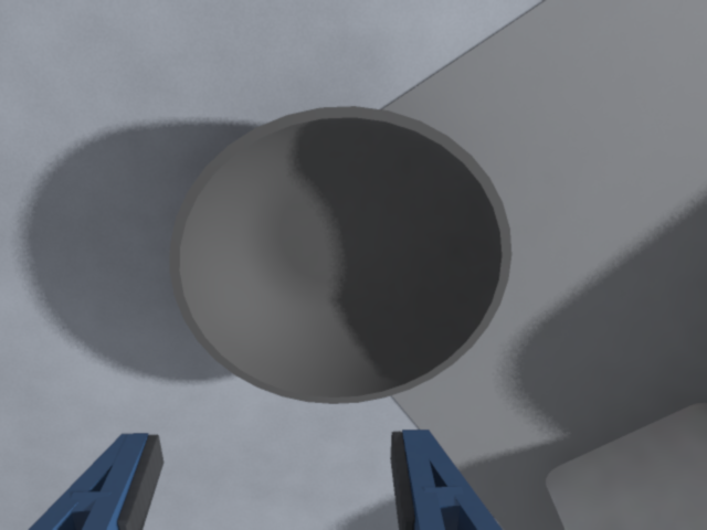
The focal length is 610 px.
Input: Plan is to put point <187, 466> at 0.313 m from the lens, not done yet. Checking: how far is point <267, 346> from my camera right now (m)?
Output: About 0.213 m.
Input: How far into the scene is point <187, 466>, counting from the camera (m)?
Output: About 0.267 m.
